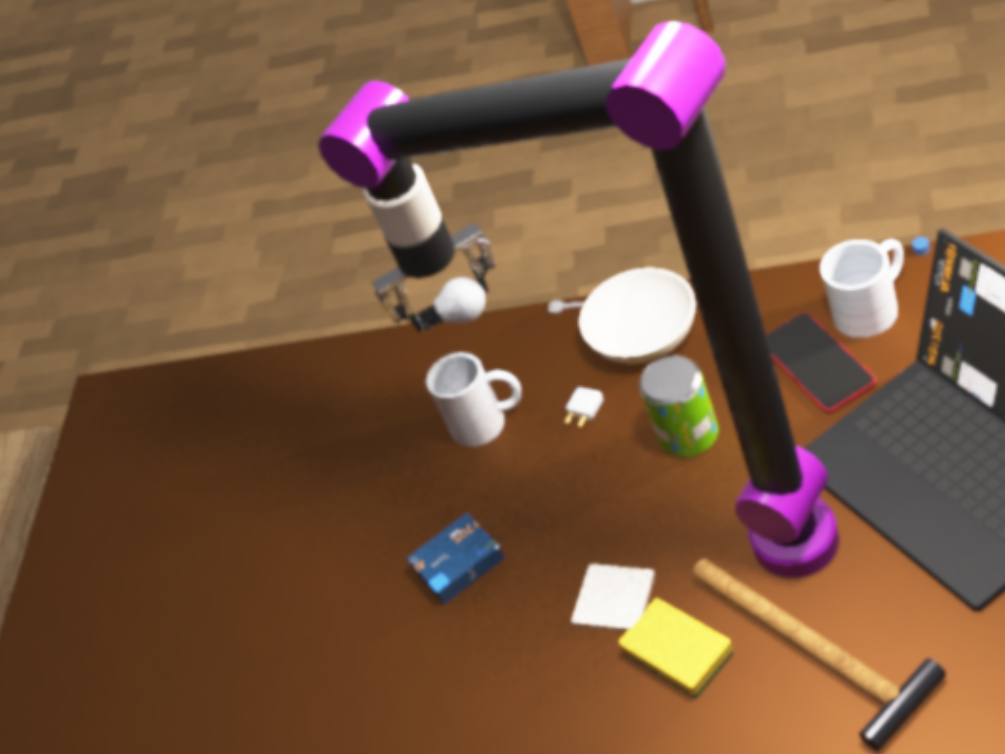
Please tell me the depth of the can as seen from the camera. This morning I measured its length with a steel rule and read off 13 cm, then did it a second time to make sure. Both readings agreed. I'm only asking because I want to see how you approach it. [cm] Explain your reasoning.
True size = 13.0 cm (as stated)
Edges: (663, 358), (694, 454)
Size in the image = √((694 - 663)² + (454 - 358)²) = 101 px
Focal length ≈ 1770 px
Depth = focal length · true size / size in the image = 1770 · 13.0 / 101 = 227.8 cm
